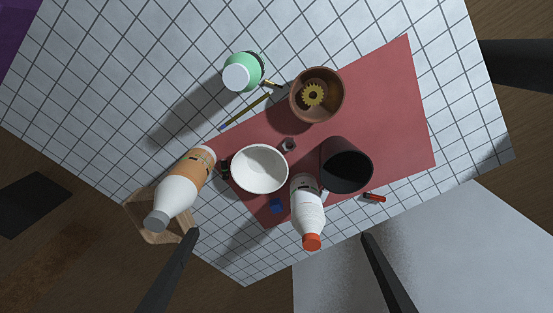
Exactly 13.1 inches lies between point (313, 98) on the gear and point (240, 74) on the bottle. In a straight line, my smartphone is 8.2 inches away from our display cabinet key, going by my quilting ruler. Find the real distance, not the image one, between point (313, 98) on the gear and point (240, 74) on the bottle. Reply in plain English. No need to estimate: it's 13.1 inches.
